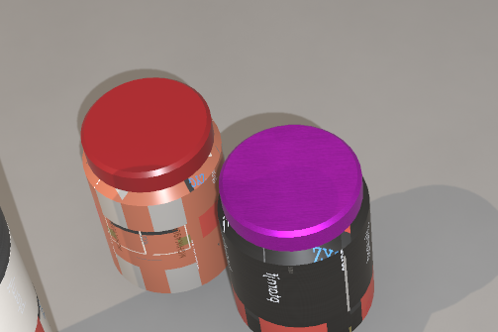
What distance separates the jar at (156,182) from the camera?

Relative to the camera, the jar at (156,182) sits at a depth of 607 millimeters.

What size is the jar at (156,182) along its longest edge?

The true length of the jar at (156,182), not its pixel size, is 114 millimeters.

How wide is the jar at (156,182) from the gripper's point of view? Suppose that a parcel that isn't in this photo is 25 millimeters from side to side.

The true width of the jar at (156,182) is 64 millimeters.

